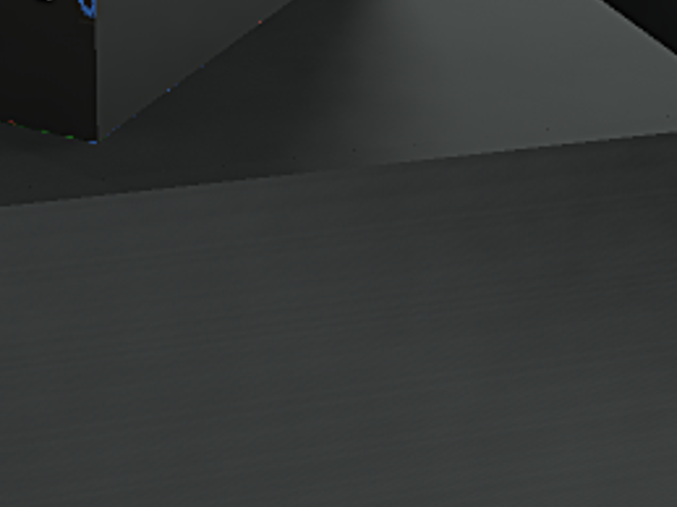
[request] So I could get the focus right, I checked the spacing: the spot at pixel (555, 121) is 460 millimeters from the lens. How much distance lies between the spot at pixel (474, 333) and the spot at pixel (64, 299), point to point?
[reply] around 104 millimeters
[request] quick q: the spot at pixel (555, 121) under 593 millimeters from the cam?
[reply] yes
